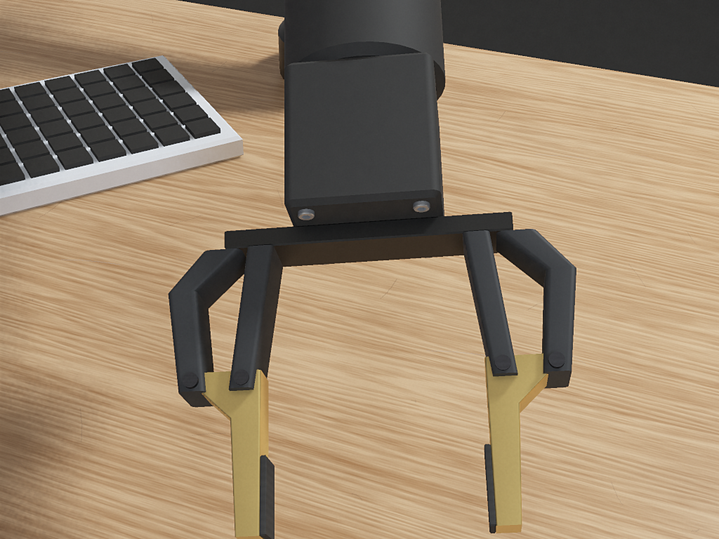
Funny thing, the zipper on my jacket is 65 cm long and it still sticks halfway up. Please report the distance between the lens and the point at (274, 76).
approx. 75.2 cm
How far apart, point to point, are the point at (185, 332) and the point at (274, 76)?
approx. 44.4 cm
